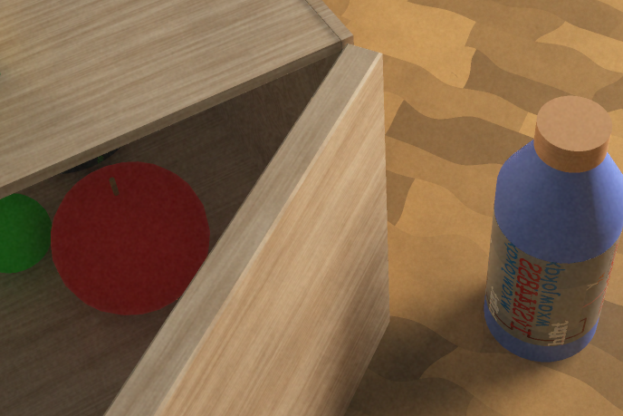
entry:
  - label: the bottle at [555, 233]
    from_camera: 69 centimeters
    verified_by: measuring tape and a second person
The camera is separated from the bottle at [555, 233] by 69 centimeters.
